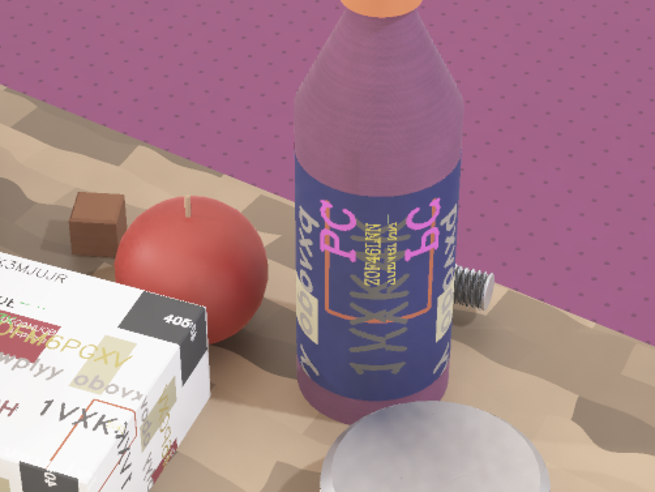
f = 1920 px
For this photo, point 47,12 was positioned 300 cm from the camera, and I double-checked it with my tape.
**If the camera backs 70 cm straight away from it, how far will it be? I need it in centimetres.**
370

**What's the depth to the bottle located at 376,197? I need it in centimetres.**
75.9

